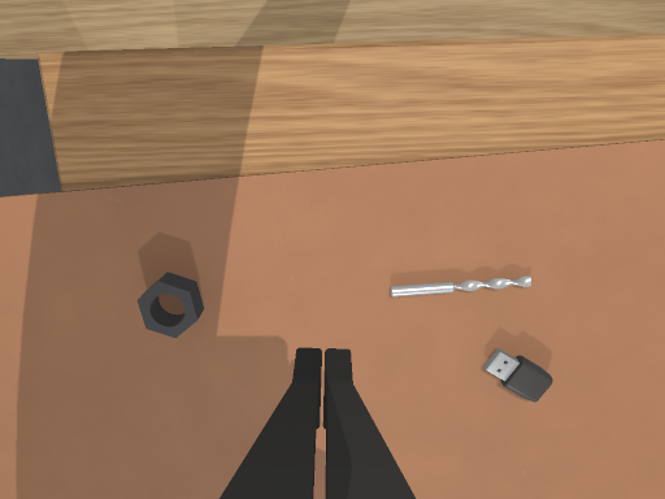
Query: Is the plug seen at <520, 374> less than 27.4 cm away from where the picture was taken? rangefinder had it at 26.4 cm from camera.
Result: yes
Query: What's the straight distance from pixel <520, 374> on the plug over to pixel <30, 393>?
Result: 23.9 cm
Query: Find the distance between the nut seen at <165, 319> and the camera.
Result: Depth: 26.2 cm.
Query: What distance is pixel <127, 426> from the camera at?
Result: That's 28.8 cm.
